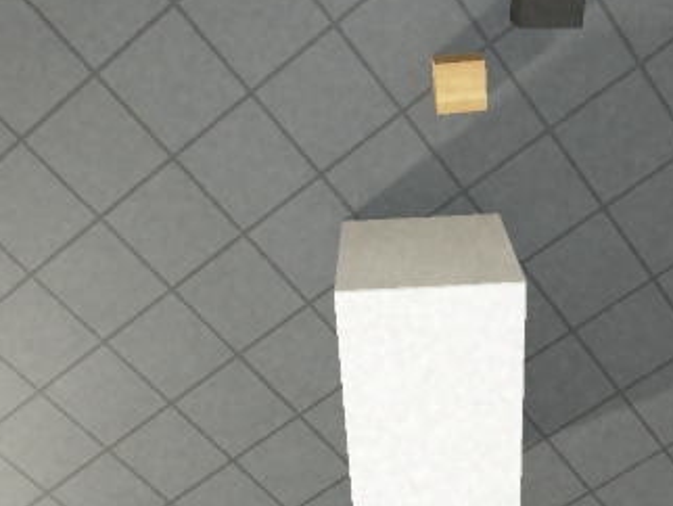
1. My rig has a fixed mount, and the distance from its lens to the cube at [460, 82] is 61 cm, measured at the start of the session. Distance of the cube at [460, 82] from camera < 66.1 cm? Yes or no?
Yes
